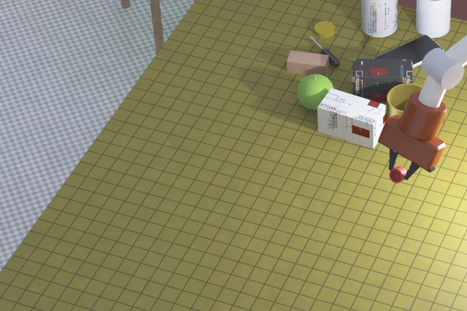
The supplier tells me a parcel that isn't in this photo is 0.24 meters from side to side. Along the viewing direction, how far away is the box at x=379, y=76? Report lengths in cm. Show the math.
True span ≈ 12.6 cm
Endpoints: (352, 80), (412, 80)
Span in the image = 412 - 352 = 60 px
Focal length ≈ 1660 px
Depth = focal length × true span / span in the image = 1660 × 12.6 / 60 = 348.6 cm
